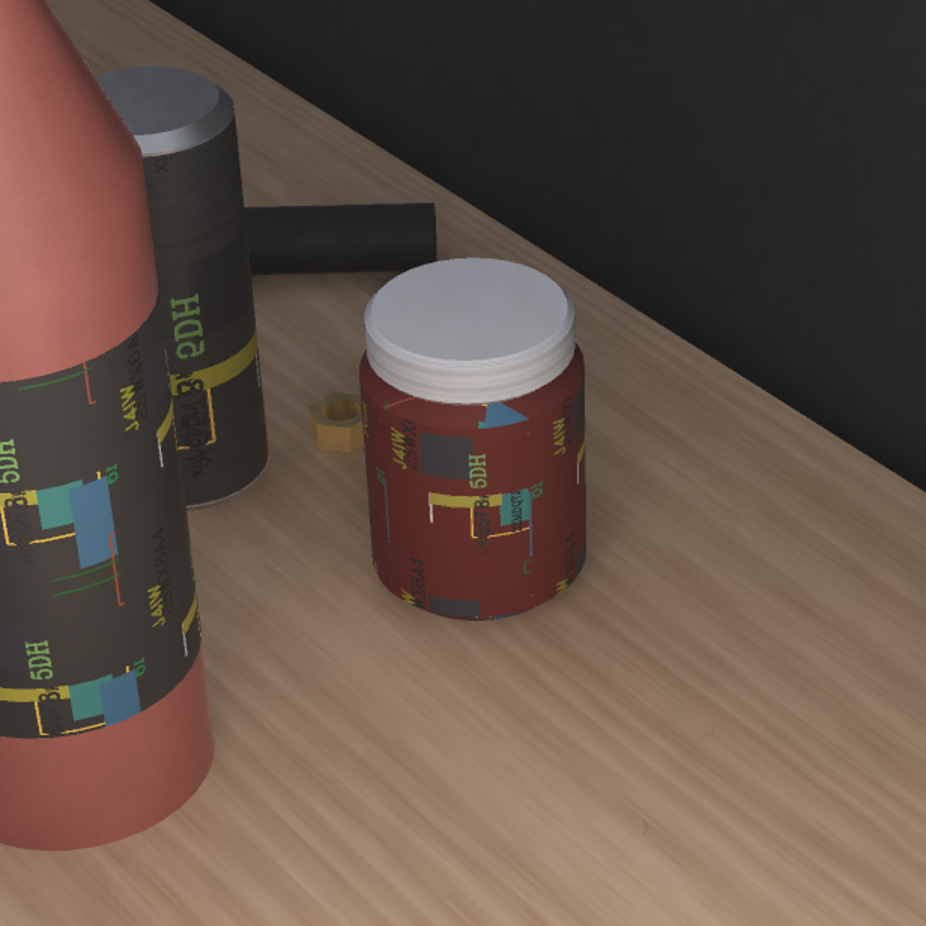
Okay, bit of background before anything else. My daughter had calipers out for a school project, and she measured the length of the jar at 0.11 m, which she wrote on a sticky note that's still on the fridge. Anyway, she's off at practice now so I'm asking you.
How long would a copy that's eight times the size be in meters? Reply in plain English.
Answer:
Going by the figure you gave, it's 0.88 m.
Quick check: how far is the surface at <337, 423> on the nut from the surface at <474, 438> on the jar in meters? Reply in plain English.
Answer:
It comes to 0.129 m.
